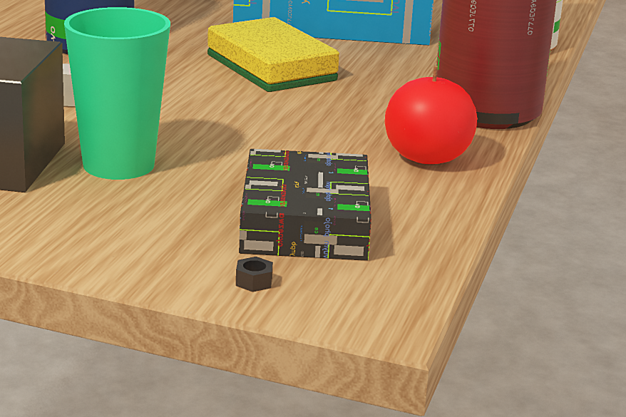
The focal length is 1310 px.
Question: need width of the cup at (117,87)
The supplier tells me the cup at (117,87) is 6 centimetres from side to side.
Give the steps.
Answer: Actual span = 6.0 cm, as given
No estimate is needed, so the answer is 6.0 cm.
